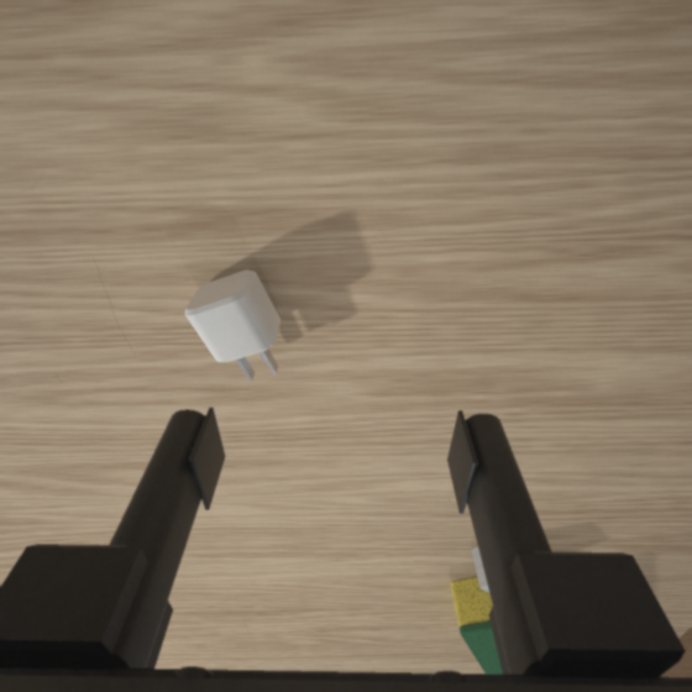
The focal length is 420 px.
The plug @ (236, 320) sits 17.5 centimetres from the camera.
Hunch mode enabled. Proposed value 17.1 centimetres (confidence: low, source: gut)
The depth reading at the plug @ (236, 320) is 17.5 centimetres.
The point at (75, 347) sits 21.7 centimetres from the camera.
